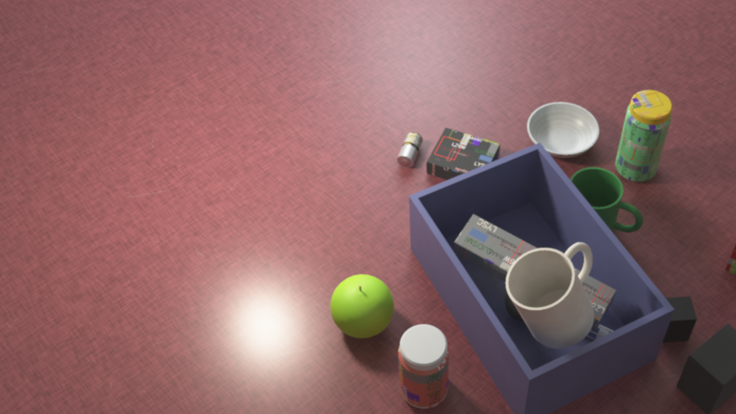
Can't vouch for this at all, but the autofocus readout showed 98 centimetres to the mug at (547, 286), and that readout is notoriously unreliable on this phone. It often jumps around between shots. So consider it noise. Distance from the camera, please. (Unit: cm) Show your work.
Actual size ~ 8.9 cm
Opposite edges: (510, 296), (587, 295)
Size in the image = sqrt((587 - 510)**2 + (296 - 295)**2) = 77 px
Focal length ~ 950 px
Distance from the camera = focal length * actual size / size in the image = 950 * 8.9 / 77 = 109.8 cm
